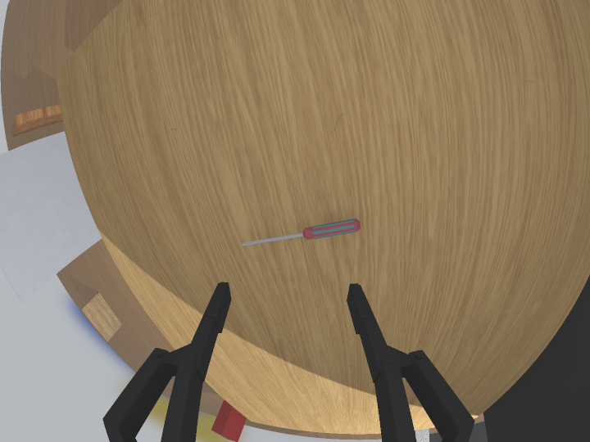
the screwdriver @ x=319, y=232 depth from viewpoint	202 millimeters.
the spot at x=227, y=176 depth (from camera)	209 millimeters.
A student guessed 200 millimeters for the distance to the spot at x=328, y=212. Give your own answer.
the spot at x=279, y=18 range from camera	136 millimeters.
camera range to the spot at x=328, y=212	204 millimeters.
